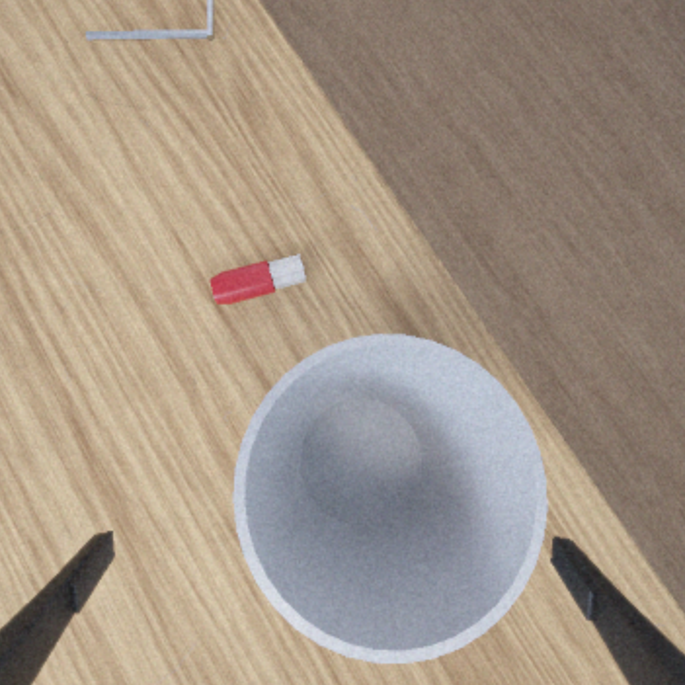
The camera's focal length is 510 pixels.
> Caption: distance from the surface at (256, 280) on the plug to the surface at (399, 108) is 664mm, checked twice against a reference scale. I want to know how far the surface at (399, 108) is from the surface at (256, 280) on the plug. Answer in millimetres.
664mm.
